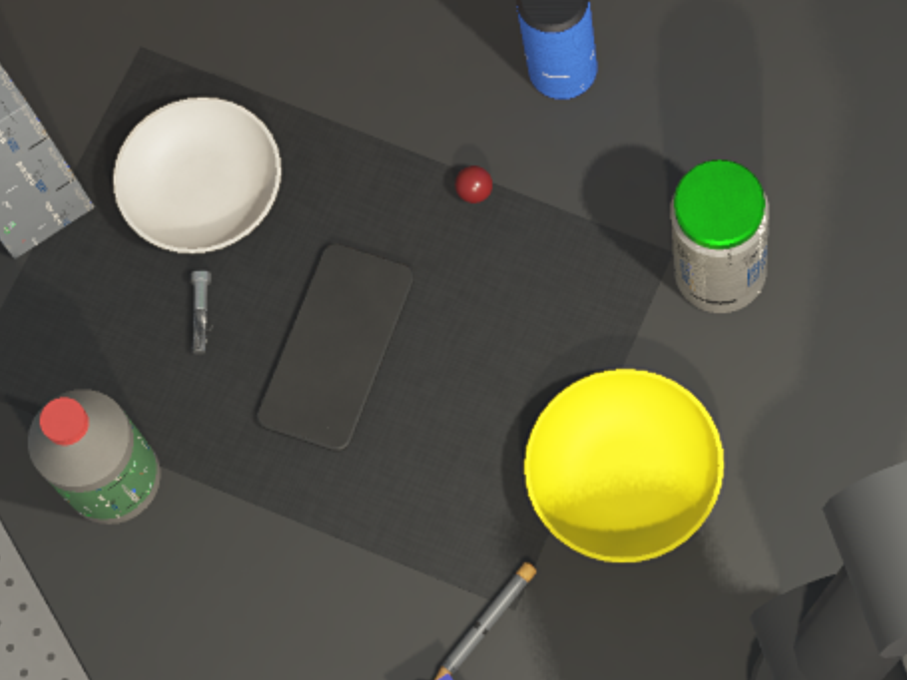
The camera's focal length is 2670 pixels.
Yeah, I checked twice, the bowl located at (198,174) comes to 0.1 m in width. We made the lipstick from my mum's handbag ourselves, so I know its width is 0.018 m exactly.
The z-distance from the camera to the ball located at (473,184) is 1.62 m.
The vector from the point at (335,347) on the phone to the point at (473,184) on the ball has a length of 0.13 m.
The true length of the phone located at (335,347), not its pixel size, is 0.12 m.
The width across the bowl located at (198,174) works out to 0.1 m.
